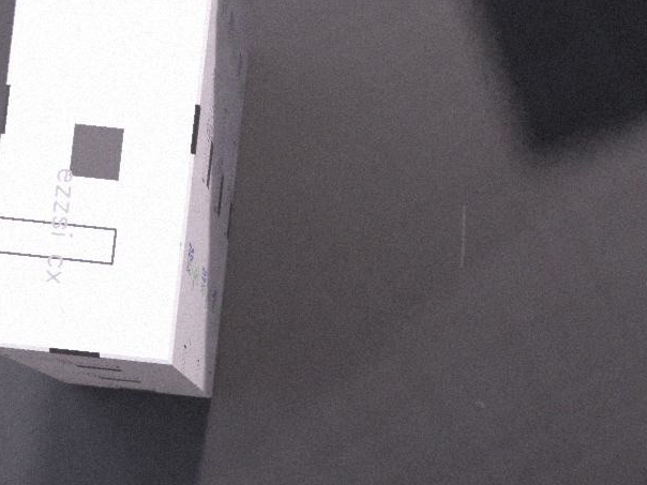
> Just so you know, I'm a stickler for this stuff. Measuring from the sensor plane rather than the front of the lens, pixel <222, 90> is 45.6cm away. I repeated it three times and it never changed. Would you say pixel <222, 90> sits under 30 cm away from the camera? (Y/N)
N
